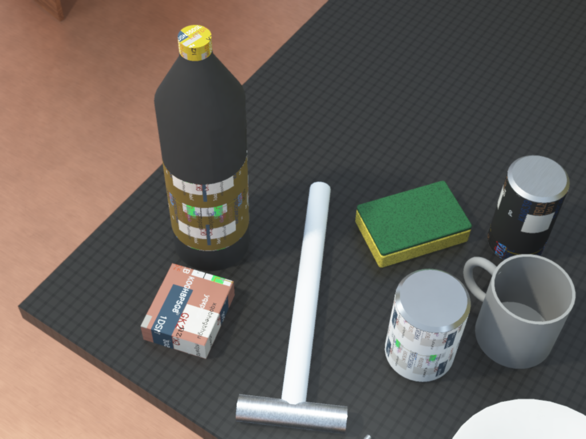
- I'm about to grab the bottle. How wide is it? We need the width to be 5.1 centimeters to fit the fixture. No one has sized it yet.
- 8.5 centimeters.
